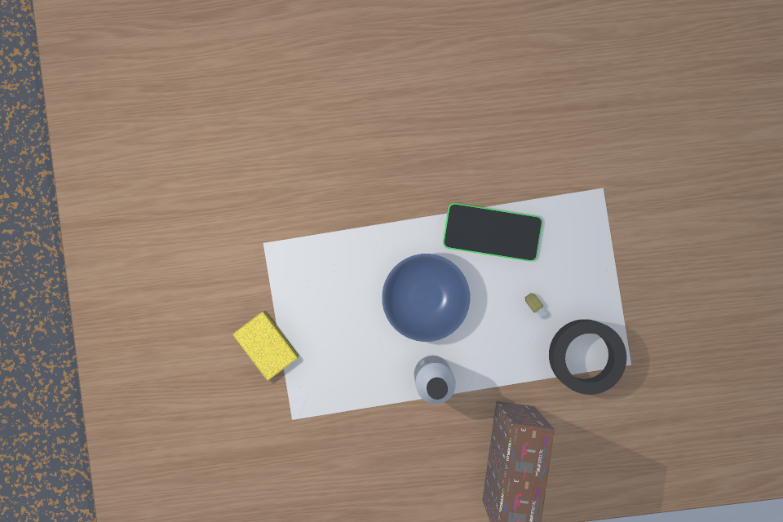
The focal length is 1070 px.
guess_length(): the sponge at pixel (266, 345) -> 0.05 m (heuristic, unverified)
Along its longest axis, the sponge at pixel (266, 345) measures 0.09 m.
